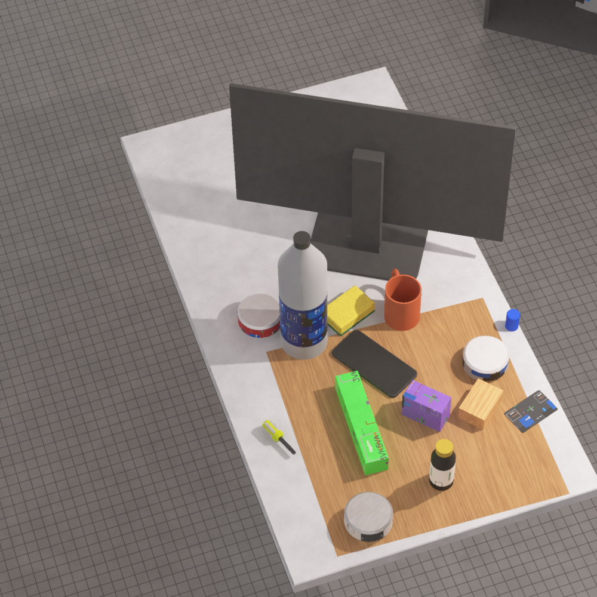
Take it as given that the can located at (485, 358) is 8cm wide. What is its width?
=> 8cm.
